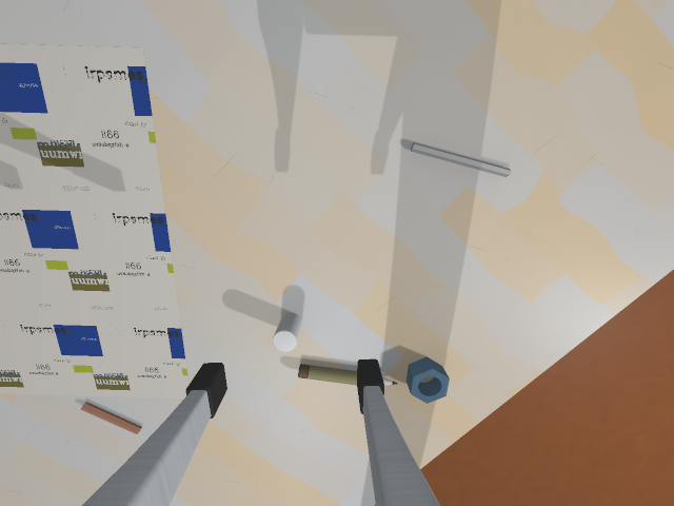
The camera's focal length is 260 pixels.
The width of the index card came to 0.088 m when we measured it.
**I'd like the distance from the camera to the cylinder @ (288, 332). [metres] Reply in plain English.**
The distance from the camera to the cylinder @ (288, 332) is 0.21 m.

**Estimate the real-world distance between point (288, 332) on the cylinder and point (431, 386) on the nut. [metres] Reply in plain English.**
Taking depth into account, point (288, 332) on the cylinder and point (431, 386) on the nut are 0.15 m apart.

